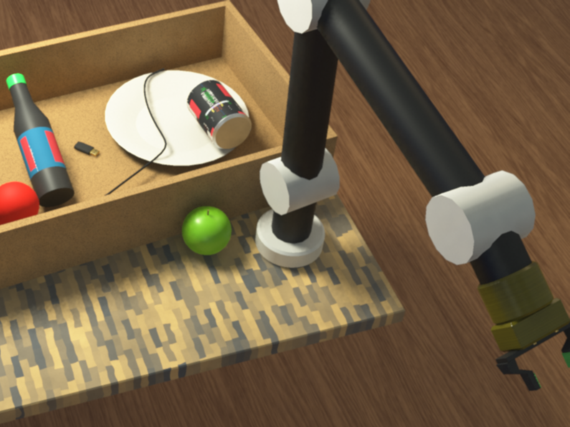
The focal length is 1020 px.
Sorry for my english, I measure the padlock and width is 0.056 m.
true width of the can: 0.07 m
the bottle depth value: 1.62 m
